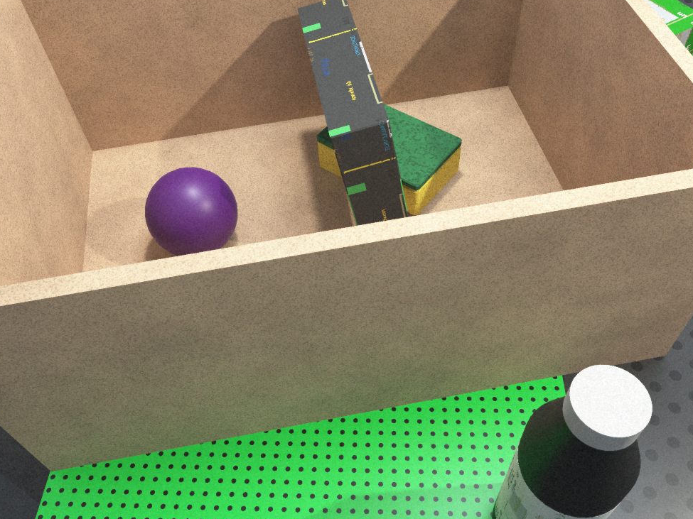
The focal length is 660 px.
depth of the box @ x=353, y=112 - 407 mm
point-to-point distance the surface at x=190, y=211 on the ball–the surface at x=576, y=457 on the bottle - 297 mm
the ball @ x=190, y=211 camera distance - 456 mm
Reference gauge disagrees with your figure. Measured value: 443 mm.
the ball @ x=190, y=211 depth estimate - 443 mm
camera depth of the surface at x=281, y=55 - 528 mm
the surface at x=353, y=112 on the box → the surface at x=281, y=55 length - 162 mm
